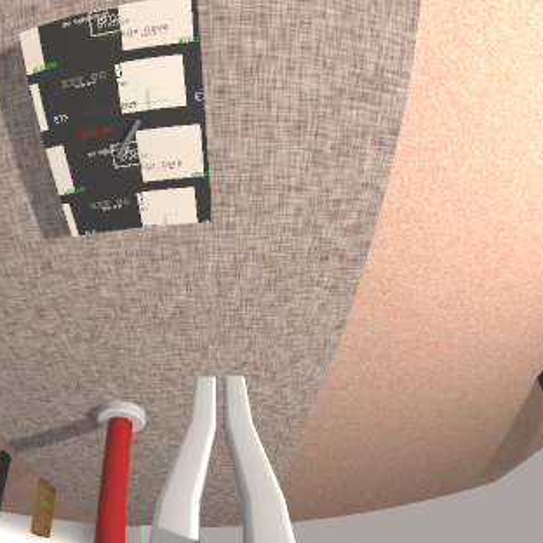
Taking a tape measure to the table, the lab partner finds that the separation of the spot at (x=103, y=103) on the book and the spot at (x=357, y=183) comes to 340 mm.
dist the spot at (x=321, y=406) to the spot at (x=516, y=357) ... 1753 mm
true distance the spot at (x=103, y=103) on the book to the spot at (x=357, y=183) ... 340 mm
